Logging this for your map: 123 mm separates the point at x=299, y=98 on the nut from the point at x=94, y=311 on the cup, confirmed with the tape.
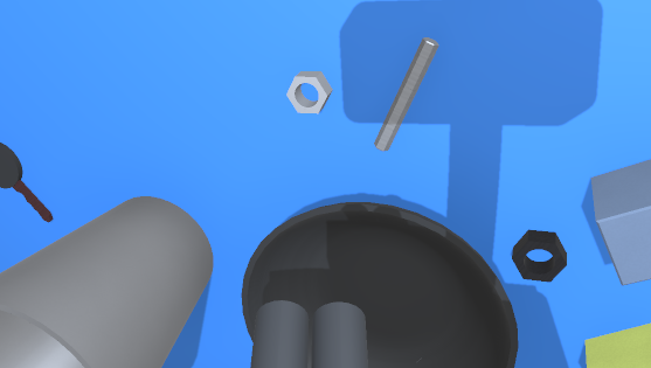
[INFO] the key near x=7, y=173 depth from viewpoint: 359 mm.
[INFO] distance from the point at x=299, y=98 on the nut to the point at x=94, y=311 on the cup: 123 mm.
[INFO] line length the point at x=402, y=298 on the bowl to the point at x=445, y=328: 26 mm.
